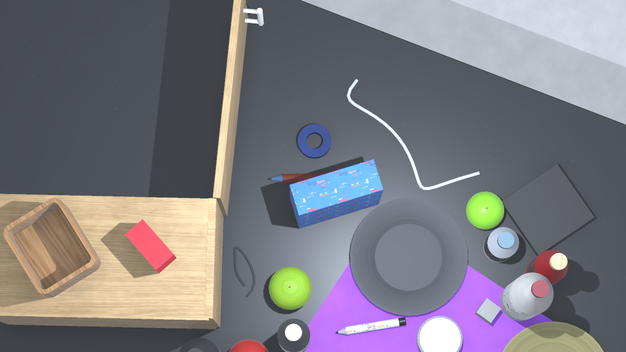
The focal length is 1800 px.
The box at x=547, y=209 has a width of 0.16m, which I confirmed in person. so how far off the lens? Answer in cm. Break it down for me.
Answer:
Physical span = 16.0 cm (given)
Edge pixels: (518, 229), (575, 190)
Span in the image = √((575 - 518)² + (229 - 190)²) = 69 px
Distance = focal length × physical span / span in the image = 1800 × 16.0 / 69 = 417.4 cm
